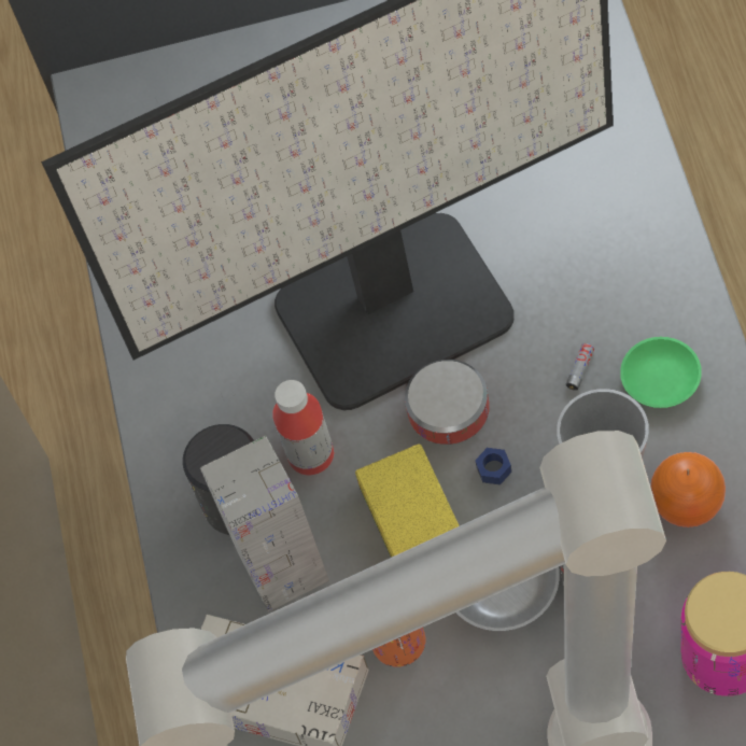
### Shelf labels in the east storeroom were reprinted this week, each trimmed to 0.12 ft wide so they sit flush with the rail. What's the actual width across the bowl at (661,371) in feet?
0.3 ft

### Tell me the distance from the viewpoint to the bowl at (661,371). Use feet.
7.2 ft

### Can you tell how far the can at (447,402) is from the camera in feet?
7.1 ft

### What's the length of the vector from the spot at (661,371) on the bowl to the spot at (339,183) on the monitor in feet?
1.3 ft

